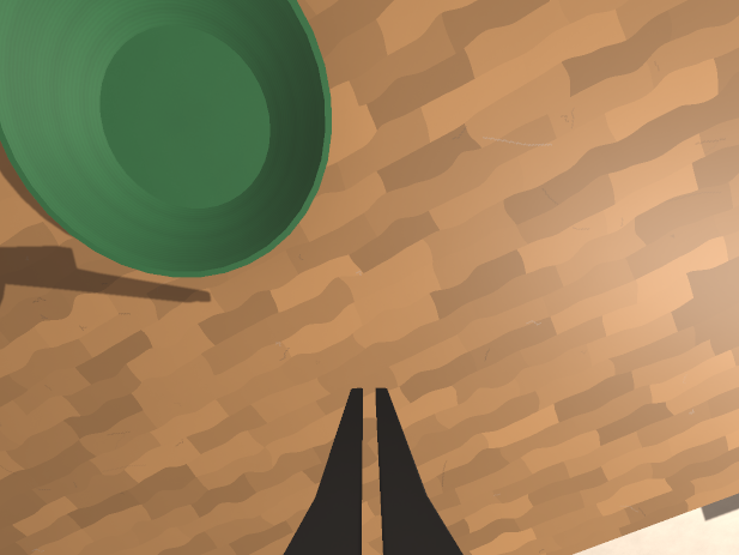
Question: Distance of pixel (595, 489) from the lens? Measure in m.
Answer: 0.232 m

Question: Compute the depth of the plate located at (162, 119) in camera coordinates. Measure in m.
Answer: 0.16 m

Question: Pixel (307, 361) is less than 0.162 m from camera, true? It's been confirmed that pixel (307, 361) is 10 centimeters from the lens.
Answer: yes

